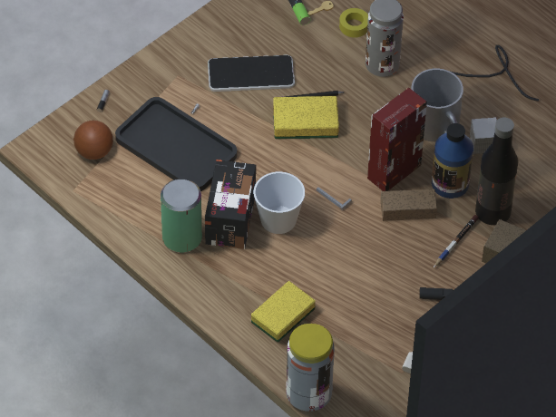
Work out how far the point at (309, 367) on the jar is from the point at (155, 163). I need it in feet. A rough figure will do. About 2 ft
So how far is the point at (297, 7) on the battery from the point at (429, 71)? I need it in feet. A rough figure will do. About 1 ft
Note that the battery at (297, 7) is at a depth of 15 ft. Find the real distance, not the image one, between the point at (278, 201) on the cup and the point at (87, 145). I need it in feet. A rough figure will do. About 1 ft
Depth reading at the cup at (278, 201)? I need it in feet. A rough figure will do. About 14 ft
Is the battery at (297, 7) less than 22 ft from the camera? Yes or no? Yes
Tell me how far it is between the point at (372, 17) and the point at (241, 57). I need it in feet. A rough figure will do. About 1 ft
